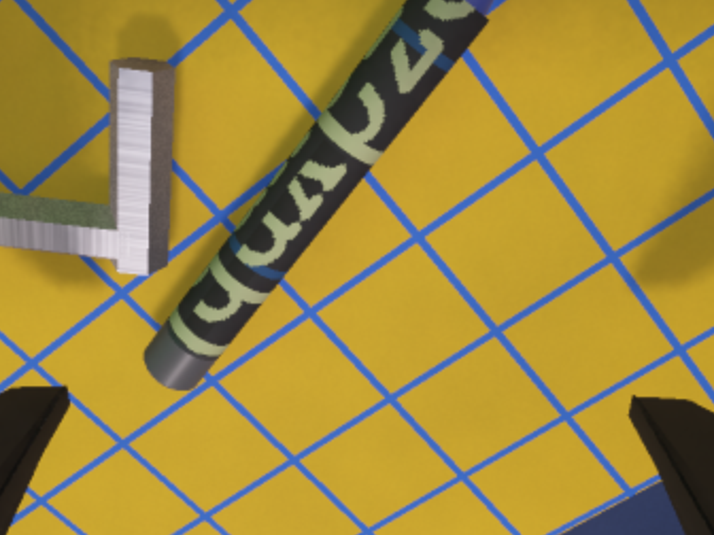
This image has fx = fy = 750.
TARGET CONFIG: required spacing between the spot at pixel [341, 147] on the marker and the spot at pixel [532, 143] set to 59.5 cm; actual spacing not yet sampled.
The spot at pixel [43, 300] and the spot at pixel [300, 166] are 5.7 cm apart.
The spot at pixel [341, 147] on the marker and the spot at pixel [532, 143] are 3.3 cm apart.
